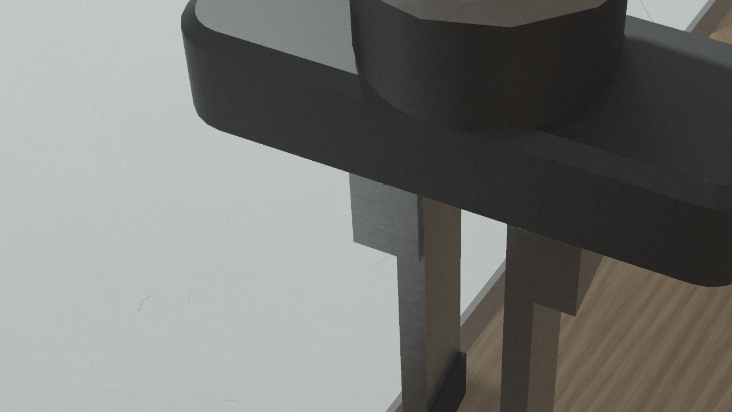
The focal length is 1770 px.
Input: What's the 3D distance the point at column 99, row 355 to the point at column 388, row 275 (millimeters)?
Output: roughly 111 mm
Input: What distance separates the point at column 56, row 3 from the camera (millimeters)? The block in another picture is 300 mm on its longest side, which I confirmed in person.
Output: roughly 748 mm
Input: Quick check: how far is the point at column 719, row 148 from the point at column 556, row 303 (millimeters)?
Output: roughly 73 mm
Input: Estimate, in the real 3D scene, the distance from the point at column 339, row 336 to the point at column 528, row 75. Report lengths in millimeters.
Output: roughly 302 mm
